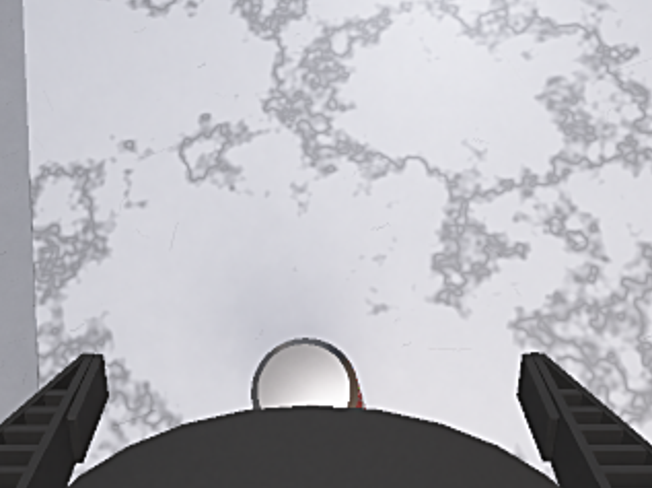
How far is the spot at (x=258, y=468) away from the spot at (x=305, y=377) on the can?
Taking depth into account, the spot at (x=305, y=377) on the can and the spot at (x=258, y=468) are 31.8 centimetres apart.

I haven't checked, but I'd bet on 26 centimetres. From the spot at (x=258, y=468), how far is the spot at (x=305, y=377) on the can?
A string stretched from the spot at (x=305, y=377) on the can to the spot at (x=258, y=468) would measure 31.8 centimetres.

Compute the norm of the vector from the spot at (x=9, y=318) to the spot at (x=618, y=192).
Taking depth into account, the spot at (x=9, y=318) and the spot at (x=618, y=192) are 122.4 centimetres apart.

